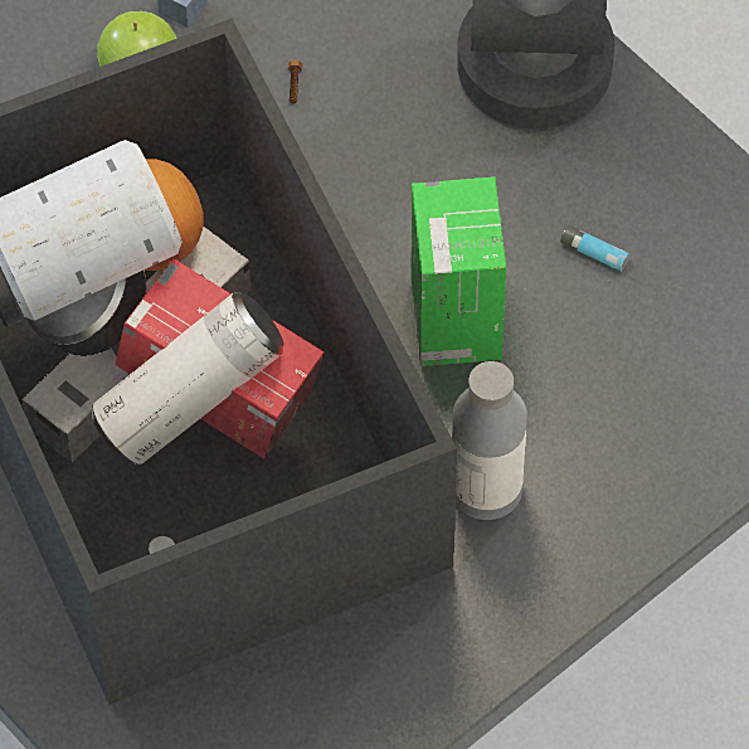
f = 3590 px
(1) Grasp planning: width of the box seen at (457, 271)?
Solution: 0.06 m
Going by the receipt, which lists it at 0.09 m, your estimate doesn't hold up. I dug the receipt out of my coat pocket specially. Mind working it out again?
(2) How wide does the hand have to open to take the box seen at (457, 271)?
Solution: 0.09 m
